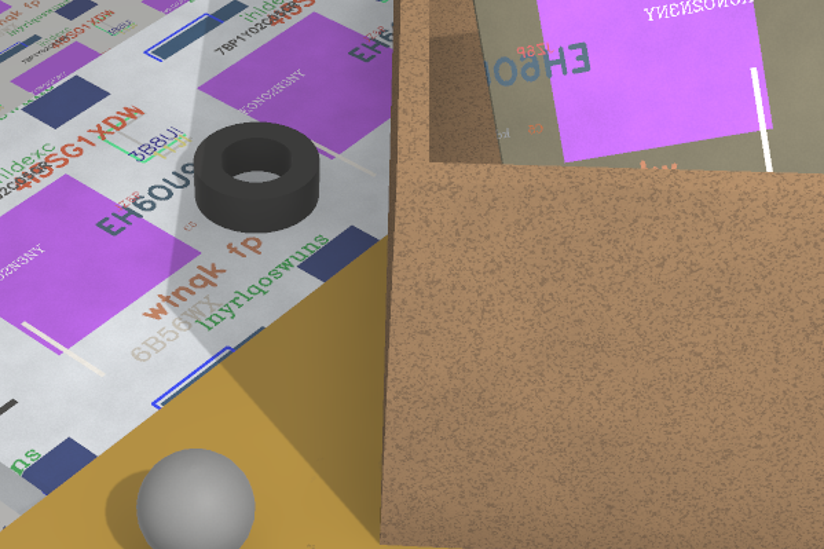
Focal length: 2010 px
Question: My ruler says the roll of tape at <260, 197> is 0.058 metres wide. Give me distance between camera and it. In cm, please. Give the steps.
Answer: True size: about 5.8 cm (from the question)
Endpoints: (194, 177), (318, 177)
Apparent size = 318 - 194 = 124 px
Distance from the camera = focal length * true size / apparent size = 2010 * 5.8 / 124 = 94.0 cm
